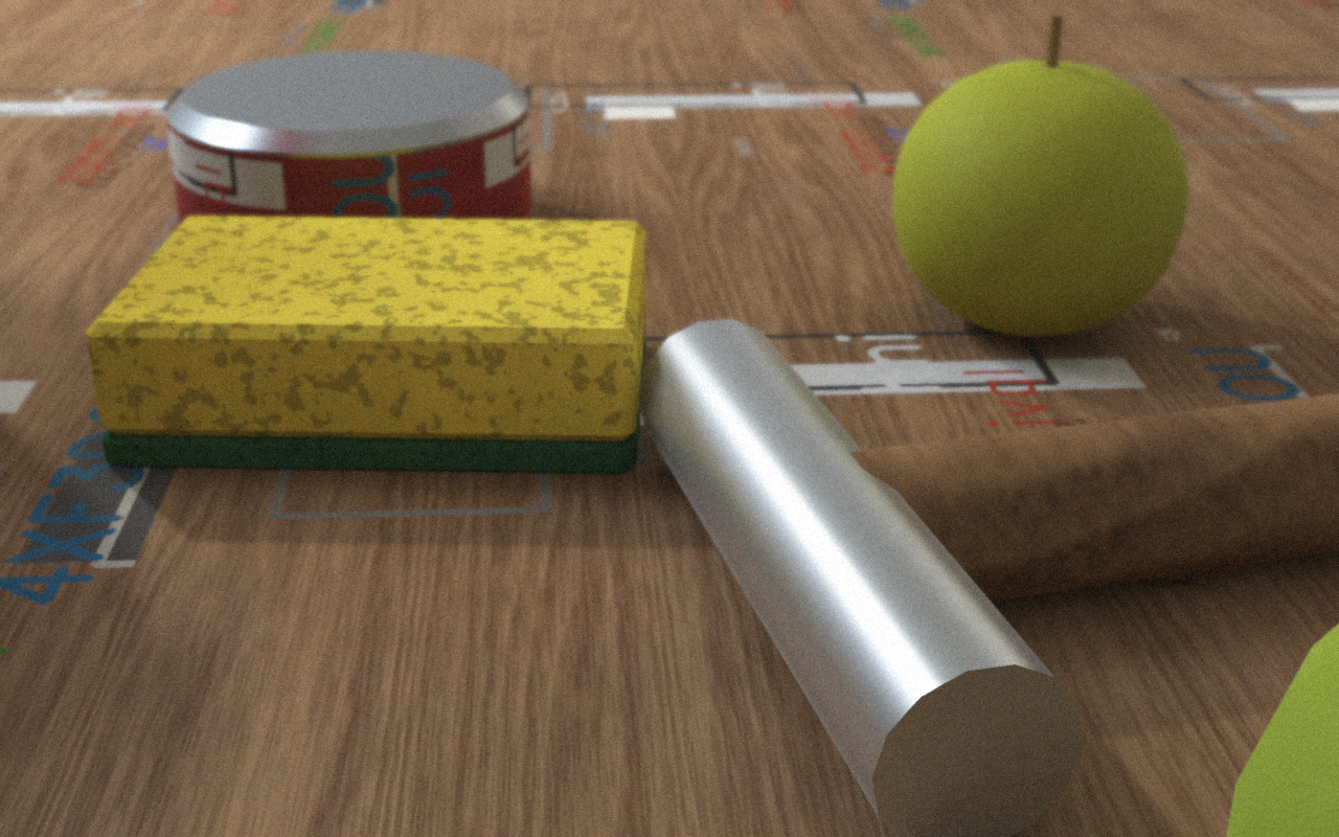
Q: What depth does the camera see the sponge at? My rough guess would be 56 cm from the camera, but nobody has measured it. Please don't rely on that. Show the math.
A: Actual size ≈ 9.4 cm
Opposite edges: (87, 341), (644, 347)
Apparent size = √((644 − 87)² + (347 − 341)²) = 557 px
Focal length ≈ 1670 px
Depth = focal length × actual size ÷ apparent size = 1670 × 9.4 ÷ 557 = 28.2 cm
